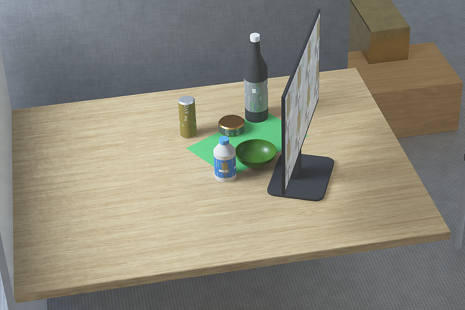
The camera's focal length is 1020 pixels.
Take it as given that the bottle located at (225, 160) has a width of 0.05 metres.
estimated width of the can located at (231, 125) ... 0.06 metres
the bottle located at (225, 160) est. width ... 0.05 metres
